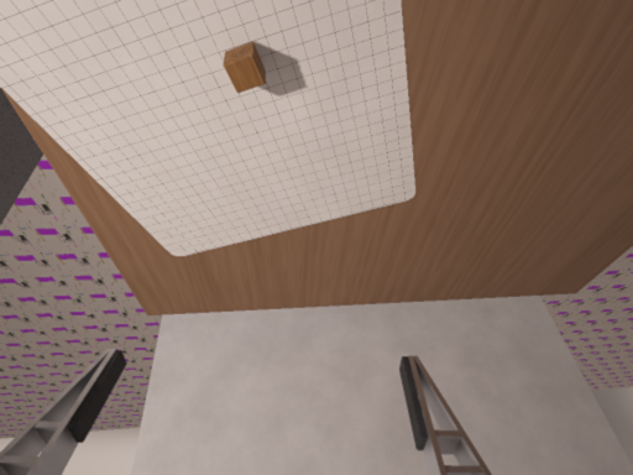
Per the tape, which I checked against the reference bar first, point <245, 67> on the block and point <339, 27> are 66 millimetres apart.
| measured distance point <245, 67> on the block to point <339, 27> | 66 millimetres |
